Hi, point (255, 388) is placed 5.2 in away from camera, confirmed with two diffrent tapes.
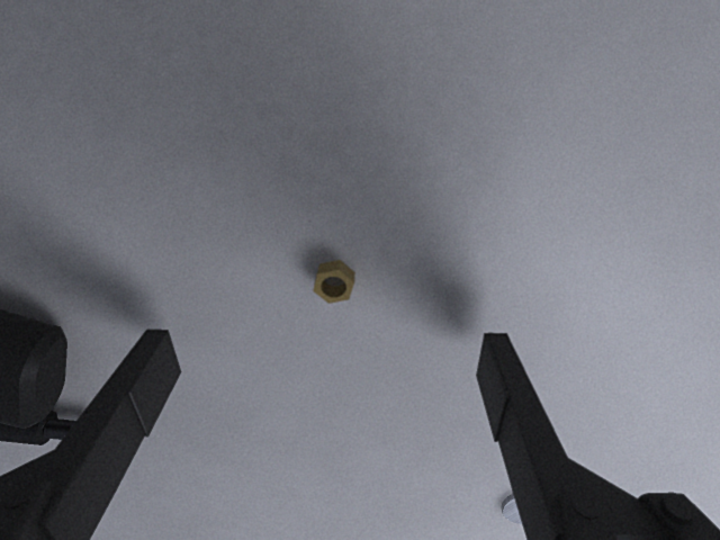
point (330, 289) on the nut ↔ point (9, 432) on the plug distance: 4.4 in
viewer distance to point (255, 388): 5.2 in
